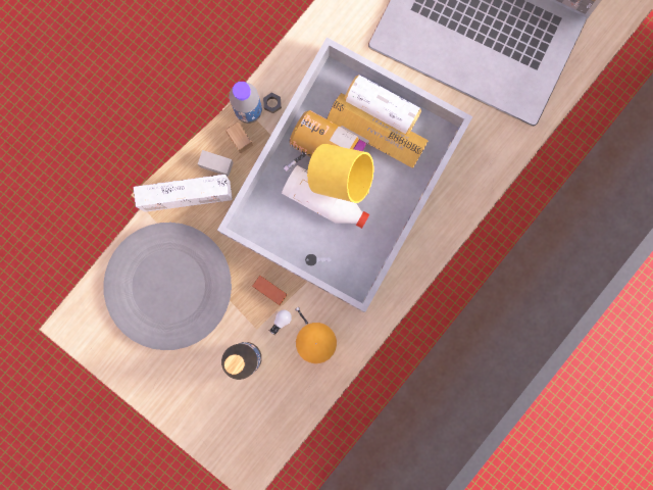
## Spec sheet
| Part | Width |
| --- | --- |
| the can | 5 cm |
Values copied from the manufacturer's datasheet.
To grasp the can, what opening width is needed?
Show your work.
Actual size = 5.0 cm (from the question)
Answer: 5.0 cm
